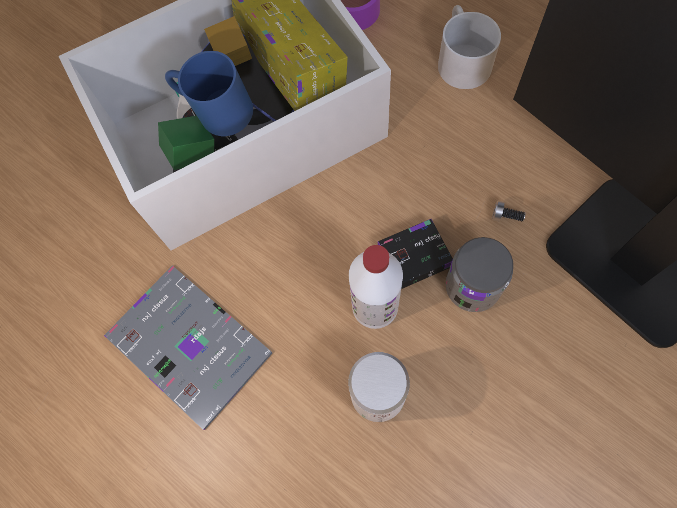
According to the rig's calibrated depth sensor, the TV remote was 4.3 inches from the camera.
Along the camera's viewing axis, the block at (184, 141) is 33.9 inches out.
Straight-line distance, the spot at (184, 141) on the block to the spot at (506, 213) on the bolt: 18.5 inches.
